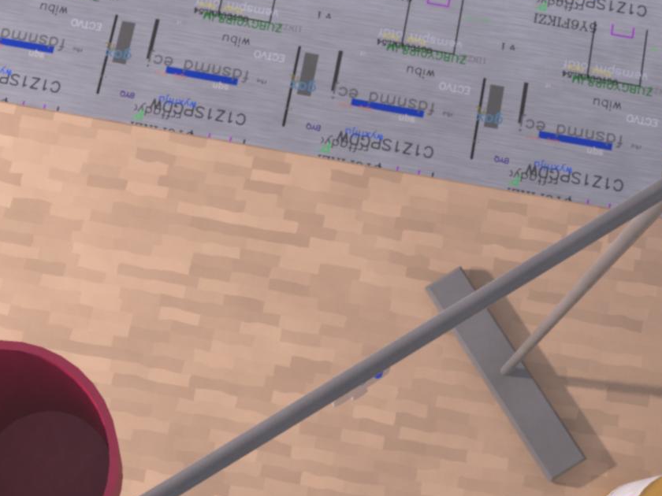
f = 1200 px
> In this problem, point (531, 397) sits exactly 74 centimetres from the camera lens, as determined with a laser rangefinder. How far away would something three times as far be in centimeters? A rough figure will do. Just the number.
222
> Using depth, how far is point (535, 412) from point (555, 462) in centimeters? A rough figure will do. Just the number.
3
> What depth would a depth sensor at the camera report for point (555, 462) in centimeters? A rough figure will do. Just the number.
73
